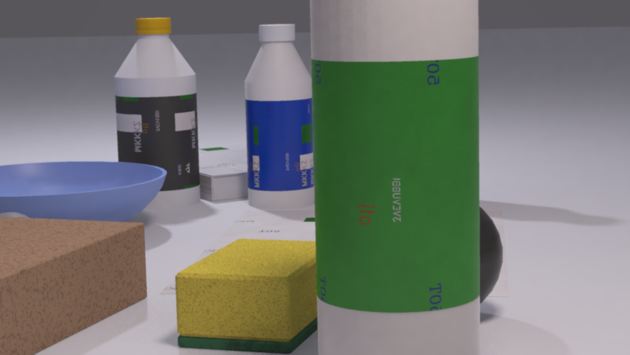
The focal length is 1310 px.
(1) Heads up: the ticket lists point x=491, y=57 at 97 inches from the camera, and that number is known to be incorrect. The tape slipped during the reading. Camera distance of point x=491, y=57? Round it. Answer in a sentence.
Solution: That's 127 inches.
